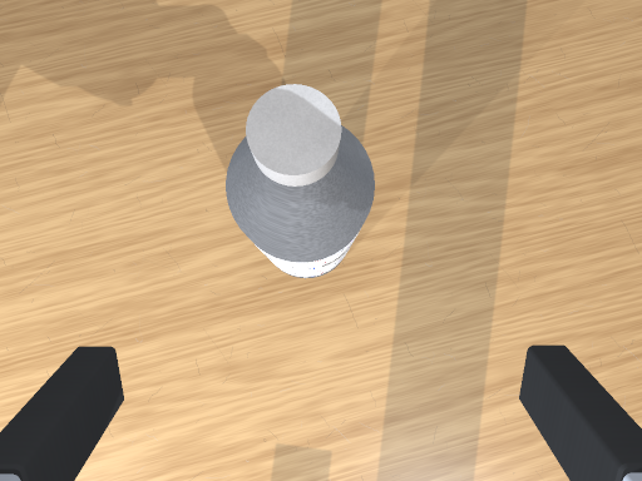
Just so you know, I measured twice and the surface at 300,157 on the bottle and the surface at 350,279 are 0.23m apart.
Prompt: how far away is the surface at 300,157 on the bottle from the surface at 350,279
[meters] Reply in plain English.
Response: I get 0.23m.

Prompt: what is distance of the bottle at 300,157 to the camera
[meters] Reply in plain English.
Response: 0.15m.

